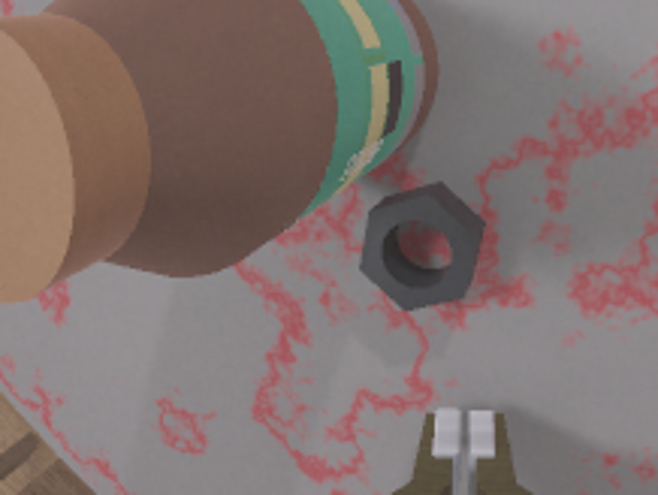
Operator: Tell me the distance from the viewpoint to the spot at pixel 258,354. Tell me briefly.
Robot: It's roughly 0.207 meters from the lens.
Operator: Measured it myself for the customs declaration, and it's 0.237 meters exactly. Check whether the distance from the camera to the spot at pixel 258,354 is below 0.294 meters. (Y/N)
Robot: Y.
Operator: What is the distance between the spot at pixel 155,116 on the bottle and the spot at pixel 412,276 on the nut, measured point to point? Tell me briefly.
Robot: It comes to 0.122 meters.
